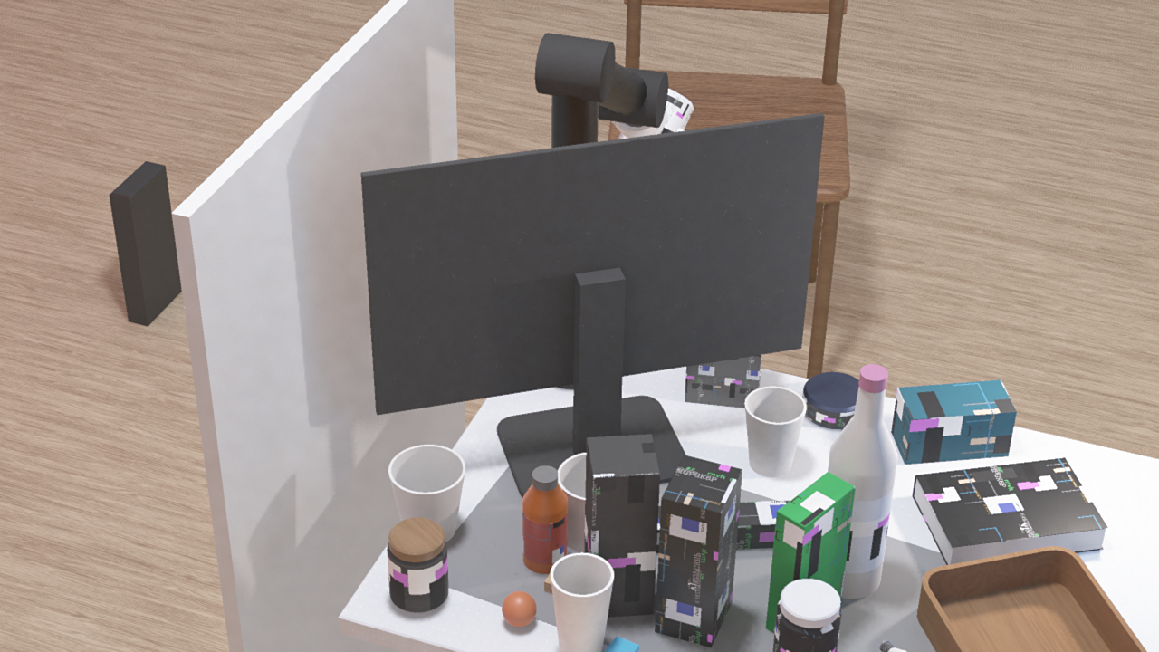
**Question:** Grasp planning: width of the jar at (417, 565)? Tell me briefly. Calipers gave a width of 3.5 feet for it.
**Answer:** I think there's been a mix-up: it looks like 0.2 feet, not 3.5 feet.

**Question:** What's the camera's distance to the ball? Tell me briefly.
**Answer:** Approximately 7.1 feet.

